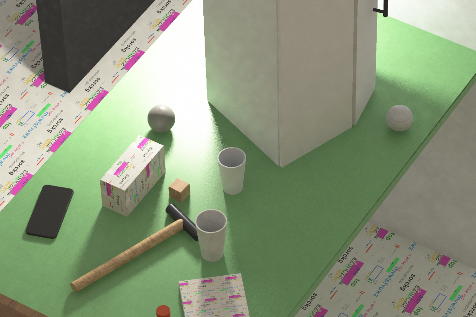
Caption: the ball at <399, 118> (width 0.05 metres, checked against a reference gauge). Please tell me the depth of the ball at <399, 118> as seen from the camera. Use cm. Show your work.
True size = 5.0 cm, as given
Edge pixels: (386, 118), (412, 118)
Size in the image = 412 − 386 = 26 px
Focal length ≈ 2400 px
Depth = focal length × true size ÷ size in the image = 2400 × 5.0 ÷ 26 = 461.5 cm
